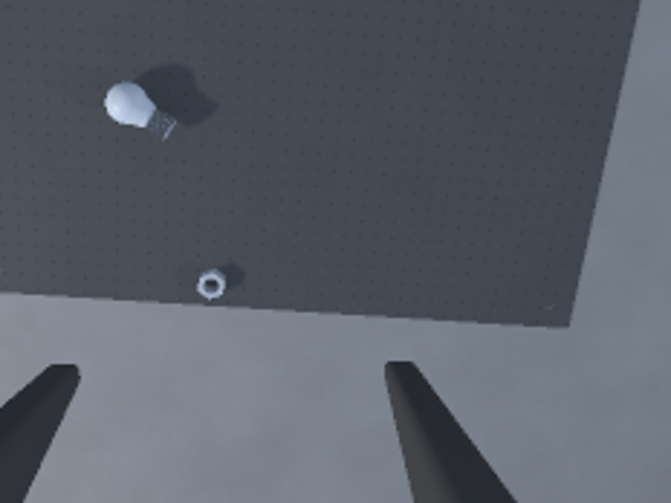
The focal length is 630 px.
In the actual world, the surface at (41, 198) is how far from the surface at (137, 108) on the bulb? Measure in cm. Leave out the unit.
9.3
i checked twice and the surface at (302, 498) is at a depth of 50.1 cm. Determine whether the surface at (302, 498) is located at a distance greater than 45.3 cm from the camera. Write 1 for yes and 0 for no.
1
